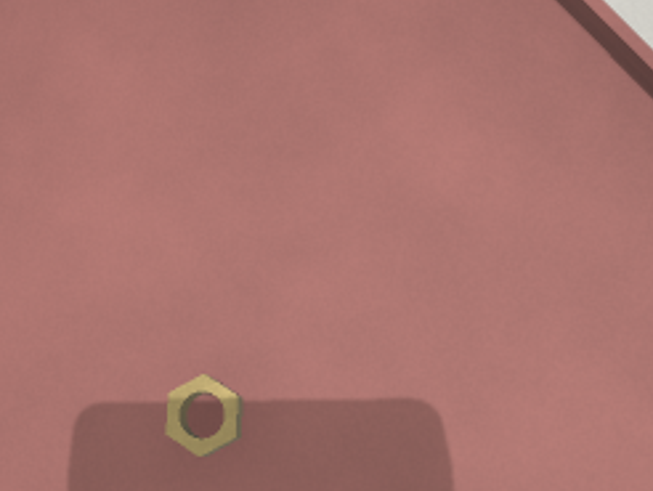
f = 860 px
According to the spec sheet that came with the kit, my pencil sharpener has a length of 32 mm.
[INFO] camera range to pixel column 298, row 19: 179 mm
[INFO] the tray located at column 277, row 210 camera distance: 170 mm
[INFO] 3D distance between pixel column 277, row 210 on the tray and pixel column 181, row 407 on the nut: 42 mm
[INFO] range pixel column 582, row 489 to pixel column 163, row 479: 75 mm
